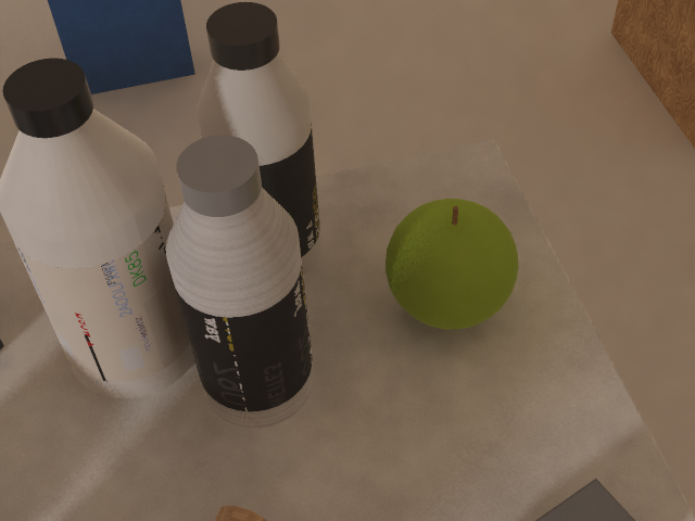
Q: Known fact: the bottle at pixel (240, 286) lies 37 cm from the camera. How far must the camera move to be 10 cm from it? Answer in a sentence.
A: Going by the figure you gave, it's 27 cm.
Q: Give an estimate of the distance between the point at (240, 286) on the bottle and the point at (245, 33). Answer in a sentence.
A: It comes to 11 cm.
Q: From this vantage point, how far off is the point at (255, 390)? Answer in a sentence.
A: The camera is 42.4 cm from the point at (255, 390).
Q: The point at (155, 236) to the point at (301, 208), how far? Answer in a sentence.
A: I get 9.2 cm.
